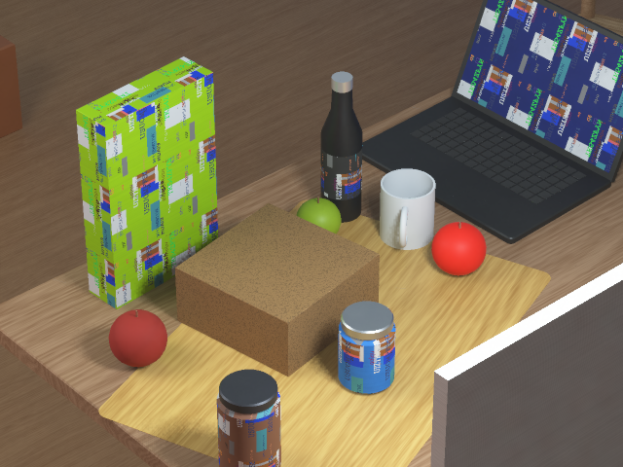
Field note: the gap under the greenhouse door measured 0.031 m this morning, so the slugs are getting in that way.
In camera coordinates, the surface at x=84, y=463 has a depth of 3.94 m.
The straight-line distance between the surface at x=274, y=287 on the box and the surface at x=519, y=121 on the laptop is 0.64 m.
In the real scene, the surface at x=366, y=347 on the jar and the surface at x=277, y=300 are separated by 0.15 m, point to point.
